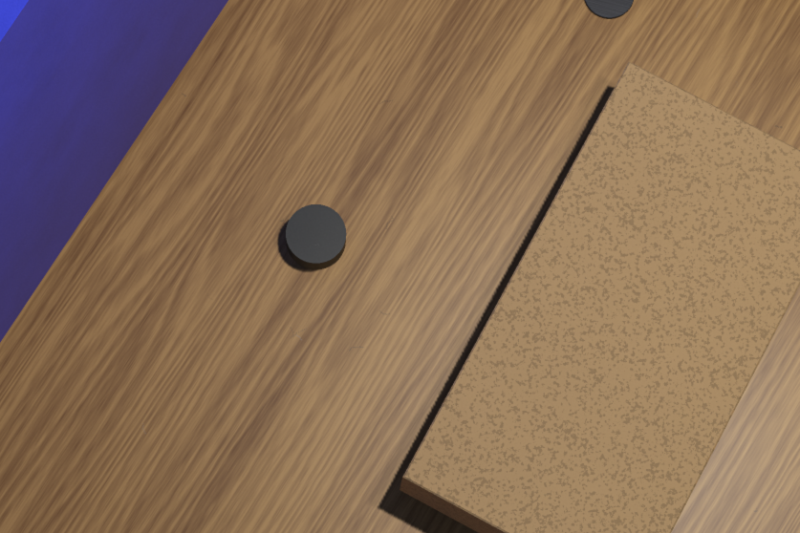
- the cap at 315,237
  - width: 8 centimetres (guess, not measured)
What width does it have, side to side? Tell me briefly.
Around 3 centimetres across.

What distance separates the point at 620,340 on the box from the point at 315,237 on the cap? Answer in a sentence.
They're about 16 centimetres apart.

